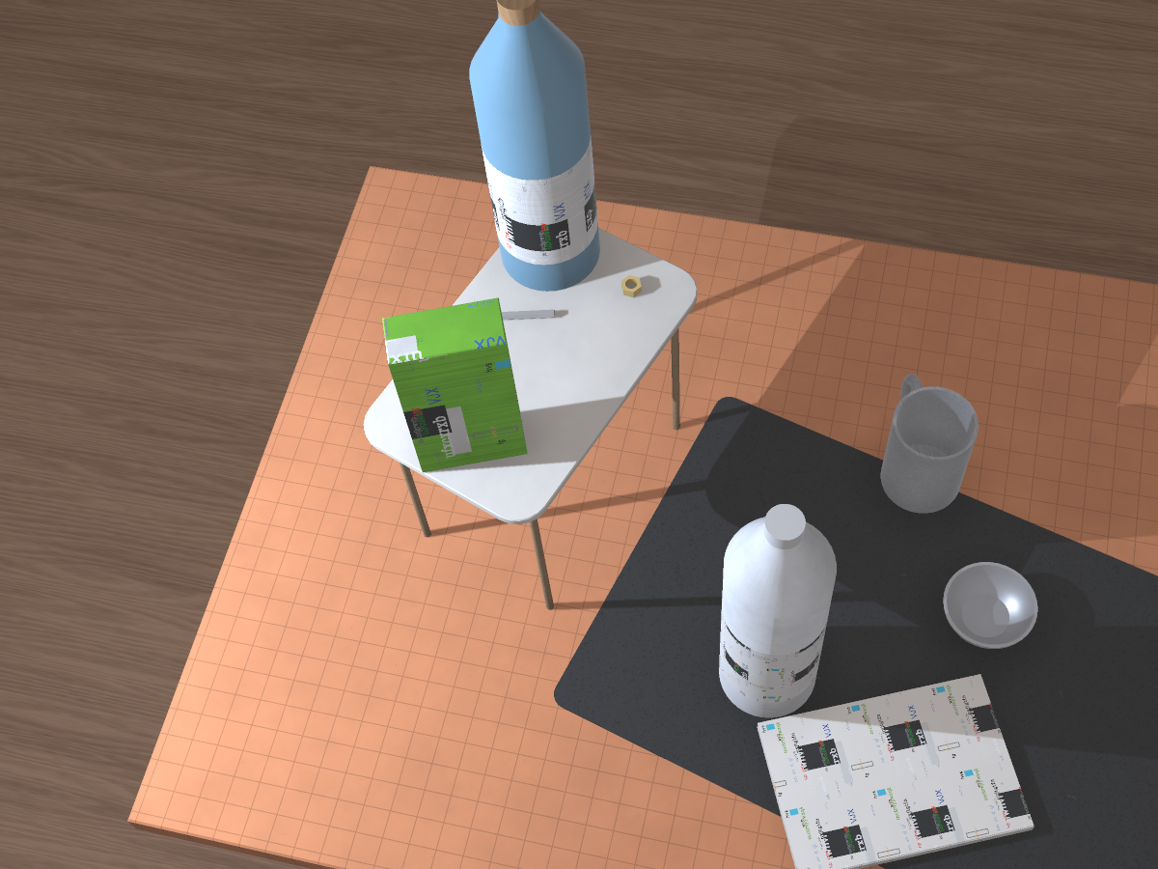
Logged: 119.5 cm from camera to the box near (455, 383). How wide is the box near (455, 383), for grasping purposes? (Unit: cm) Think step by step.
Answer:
Depth = 119.5 cm (as stated)
Edge pixels: (398, 395), (512, 375)
Apparent size = √((512 - 398)² + (395 - 375)²) = 116 px
Focal length ≈ 1590 px
Real size = depth · apparent size / focal length = 119.5 · 116 / 1590 = 8.7 cm
